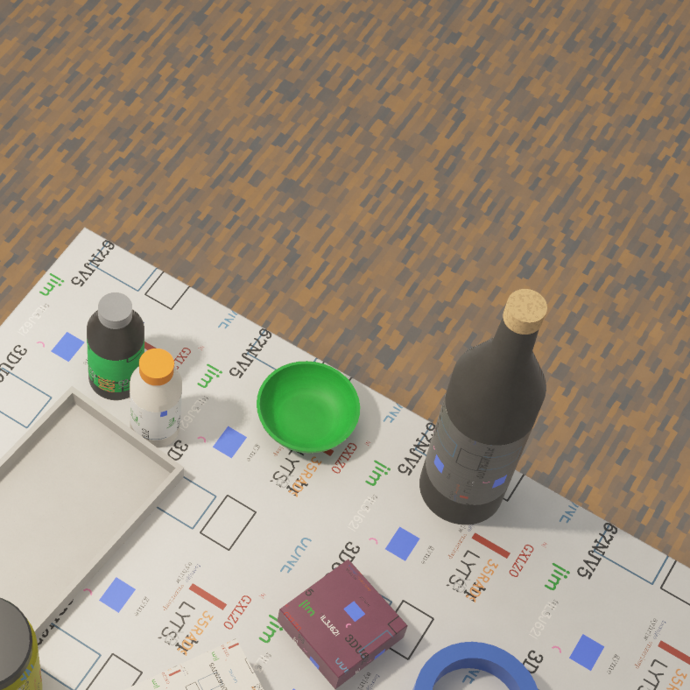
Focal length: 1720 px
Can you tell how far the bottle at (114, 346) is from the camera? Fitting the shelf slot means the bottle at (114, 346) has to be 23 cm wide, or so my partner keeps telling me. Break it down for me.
True size ≈ 5.0 cm
Edges: (87, 346), (144, 346)
Apparent size = 144 - 87 = 57 px
Distance = focal length · true size / apparent size = 1720 · 5.0 / 57 = 150.9 cm
